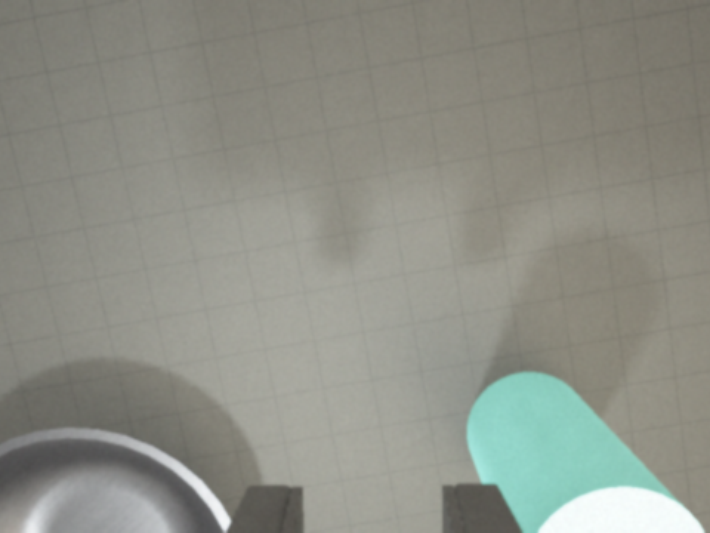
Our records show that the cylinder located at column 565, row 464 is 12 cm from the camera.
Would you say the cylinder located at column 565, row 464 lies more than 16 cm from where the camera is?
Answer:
no
